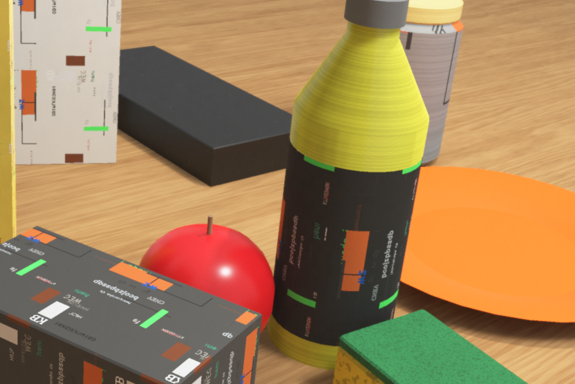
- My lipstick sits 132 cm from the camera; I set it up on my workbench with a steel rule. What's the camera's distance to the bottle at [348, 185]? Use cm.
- I'd say 45.9 cm.
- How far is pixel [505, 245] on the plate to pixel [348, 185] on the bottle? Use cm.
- 23.1 cm
